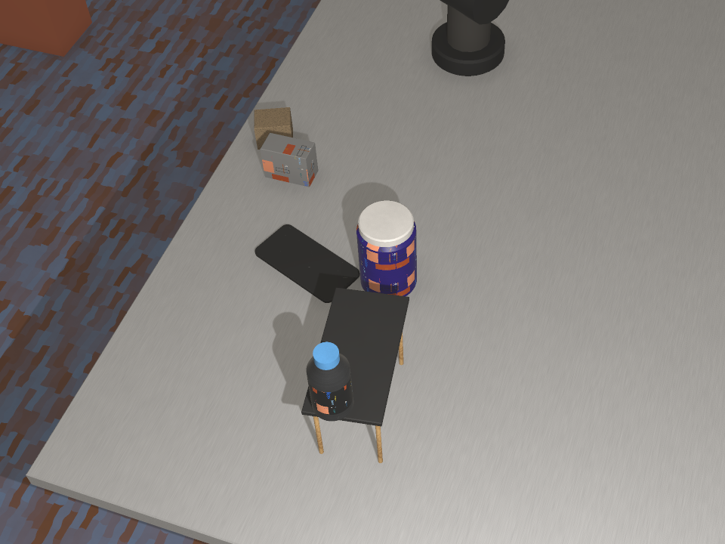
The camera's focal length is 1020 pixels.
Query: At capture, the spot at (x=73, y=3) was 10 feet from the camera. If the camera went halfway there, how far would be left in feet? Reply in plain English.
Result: That would be 5 feet.
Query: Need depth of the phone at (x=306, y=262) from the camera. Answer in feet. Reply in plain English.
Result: Along the camera's viewing axis, the phone at (x=306, y=262) is 5 feet out.
